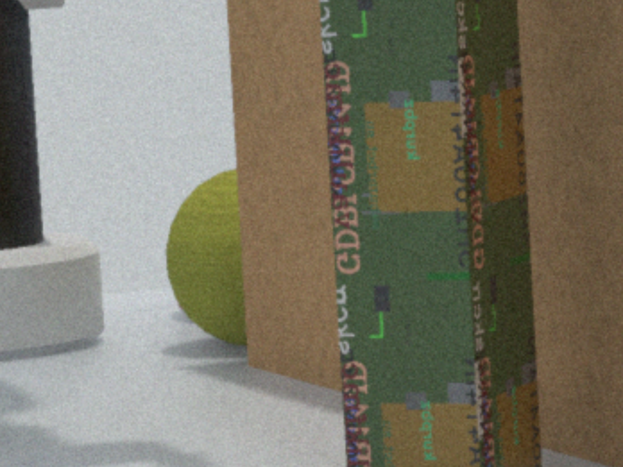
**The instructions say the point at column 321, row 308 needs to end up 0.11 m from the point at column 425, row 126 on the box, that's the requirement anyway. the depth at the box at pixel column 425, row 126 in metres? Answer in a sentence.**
The camera is 1.26 m from the box at pixel column 425, row 126.

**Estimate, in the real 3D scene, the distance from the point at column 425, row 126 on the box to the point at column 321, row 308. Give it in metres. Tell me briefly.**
That's roughly 0.25 m.

